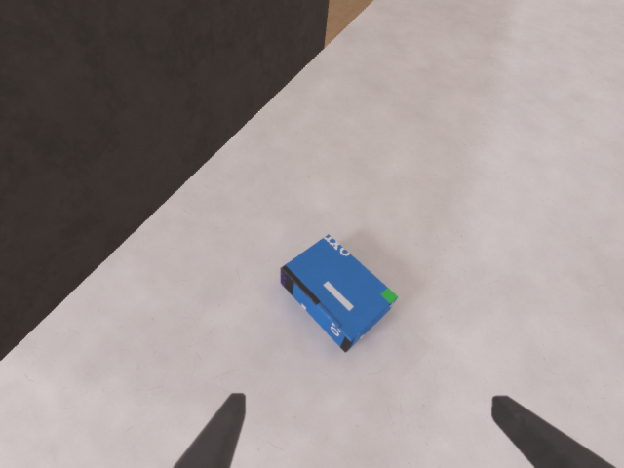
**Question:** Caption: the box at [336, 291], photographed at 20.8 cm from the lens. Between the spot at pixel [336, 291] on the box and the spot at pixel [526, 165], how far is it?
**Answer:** ~26.1 cm

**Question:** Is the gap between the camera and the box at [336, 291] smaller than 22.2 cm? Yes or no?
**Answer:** yes

